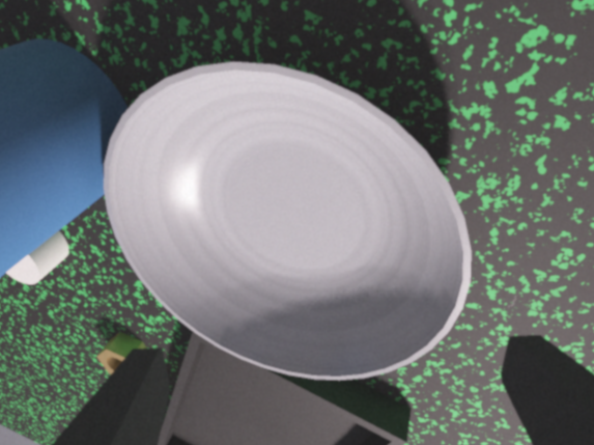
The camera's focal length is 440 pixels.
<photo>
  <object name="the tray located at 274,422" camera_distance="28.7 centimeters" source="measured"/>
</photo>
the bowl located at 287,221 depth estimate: 18.7 centimeters
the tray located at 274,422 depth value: 28.7 centimeters
